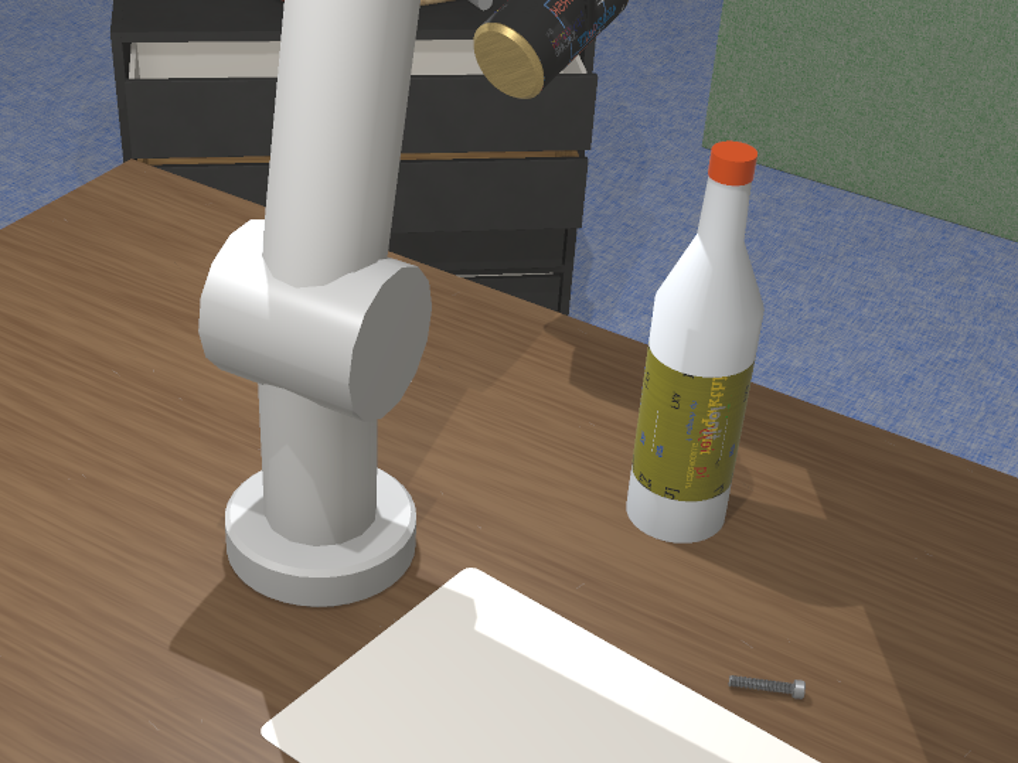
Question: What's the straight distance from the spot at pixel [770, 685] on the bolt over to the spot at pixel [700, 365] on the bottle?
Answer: 223 mm

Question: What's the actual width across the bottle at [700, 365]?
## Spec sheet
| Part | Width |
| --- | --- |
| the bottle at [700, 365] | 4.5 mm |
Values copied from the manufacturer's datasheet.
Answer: I think there's been a mix-up: it looks like 74 mm, not 4.5 mm.

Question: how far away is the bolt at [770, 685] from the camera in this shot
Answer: 1050 mm

